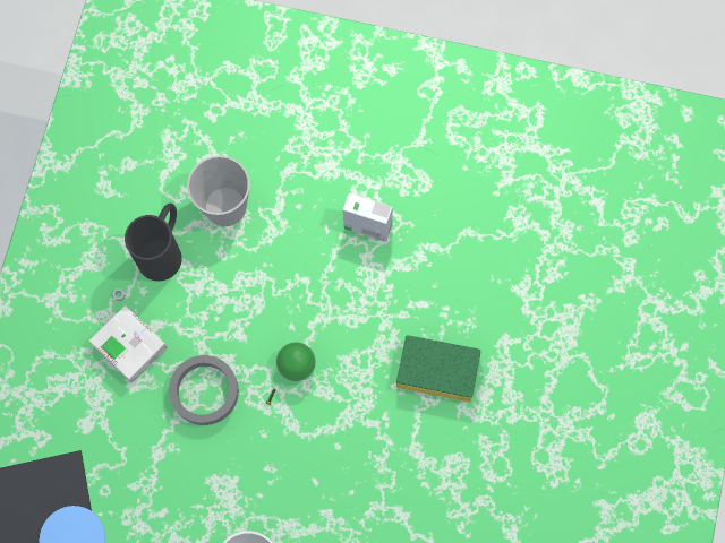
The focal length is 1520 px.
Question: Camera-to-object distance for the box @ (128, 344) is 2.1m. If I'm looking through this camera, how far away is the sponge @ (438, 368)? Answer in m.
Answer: 2.07m.

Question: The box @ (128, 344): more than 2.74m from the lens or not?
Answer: No.

